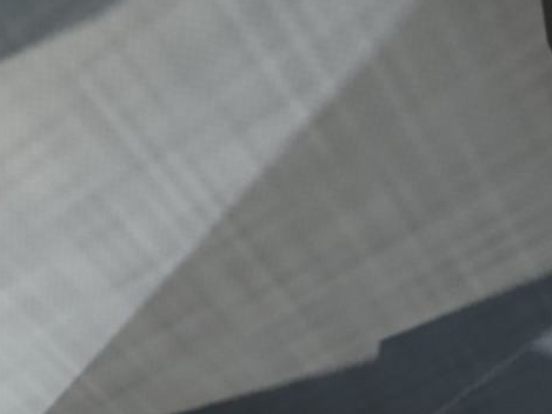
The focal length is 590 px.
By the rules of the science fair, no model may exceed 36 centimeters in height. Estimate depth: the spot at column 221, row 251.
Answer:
9.8 centimeters
